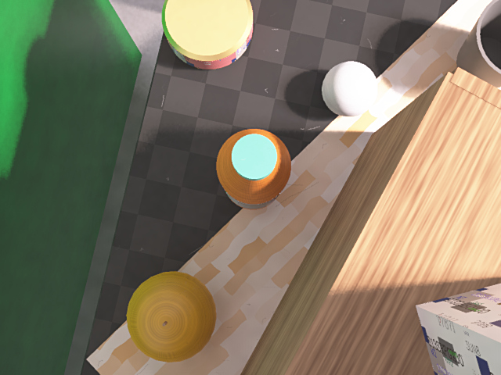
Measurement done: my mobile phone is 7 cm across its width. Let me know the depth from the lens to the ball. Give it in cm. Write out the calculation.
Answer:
Physical size: about 4.9 cm
Edges: (322, 89), (376, 89)
Size in pixels = 376 - 322 = 54 px
Focal length: about 560 px
Depth = focal length * physical size / size in pixels = 560 * 4.9 / 54 = 50.8 cm
